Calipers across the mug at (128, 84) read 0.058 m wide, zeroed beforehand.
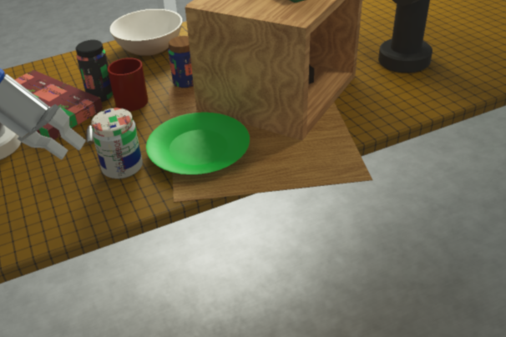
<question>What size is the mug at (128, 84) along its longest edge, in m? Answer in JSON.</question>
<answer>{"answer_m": 0.096}</answer>
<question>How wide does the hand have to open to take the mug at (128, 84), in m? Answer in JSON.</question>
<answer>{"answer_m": 0.058}</answer>
